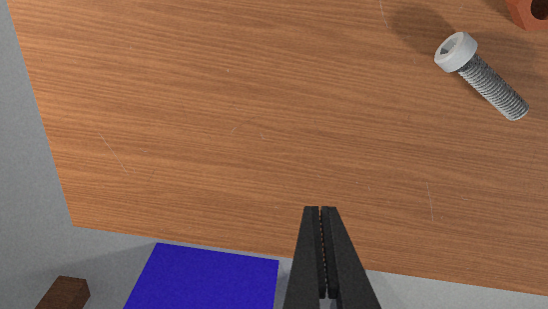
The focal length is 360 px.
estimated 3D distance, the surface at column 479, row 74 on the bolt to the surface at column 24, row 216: 87 inches
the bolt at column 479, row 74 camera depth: 11 inches
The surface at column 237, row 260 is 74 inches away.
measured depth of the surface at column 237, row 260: 74 inches
